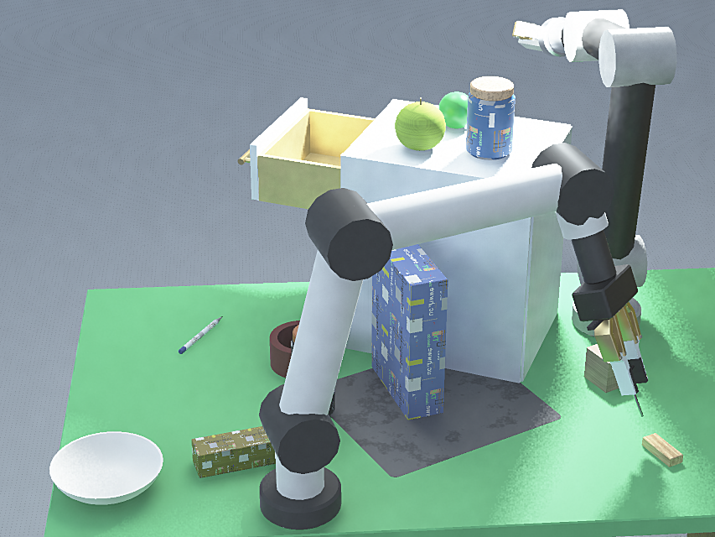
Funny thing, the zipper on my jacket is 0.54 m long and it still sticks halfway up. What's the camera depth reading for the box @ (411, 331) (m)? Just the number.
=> 2.1
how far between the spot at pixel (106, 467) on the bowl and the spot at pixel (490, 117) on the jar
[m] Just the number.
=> 0.74
